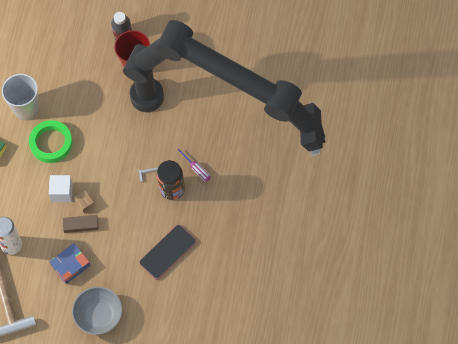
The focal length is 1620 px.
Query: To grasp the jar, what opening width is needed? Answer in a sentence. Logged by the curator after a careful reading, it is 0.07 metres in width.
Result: For the jar, the width is 0.07 metres.
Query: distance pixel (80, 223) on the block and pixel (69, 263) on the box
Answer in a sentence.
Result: Measured in 3D, the distance from pixel (80, 223) on the block to pixel (69, 263) on the box is 0.12 metres.
